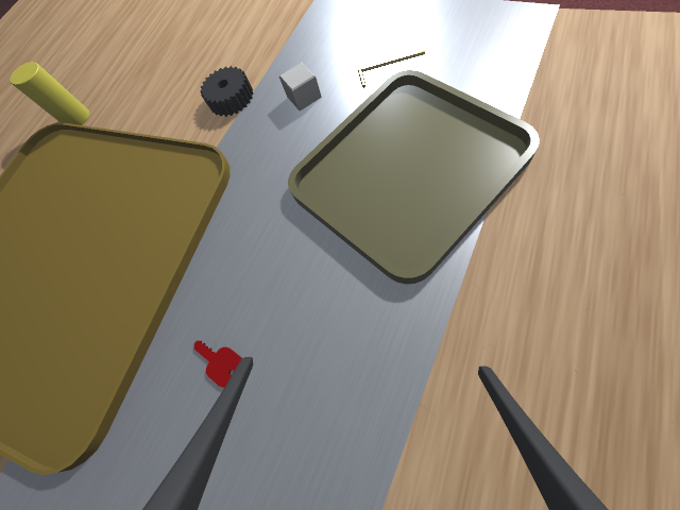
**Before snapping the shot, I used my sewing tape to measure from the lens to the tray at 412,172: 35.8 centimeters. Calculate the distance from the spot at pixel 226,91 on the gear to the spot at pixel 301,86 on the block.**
Approximately 10.2 centimeters

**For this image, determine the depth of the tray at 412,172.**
35.8 centimeters

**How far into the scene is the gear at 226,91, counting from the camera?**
Approximately 43 centimeters

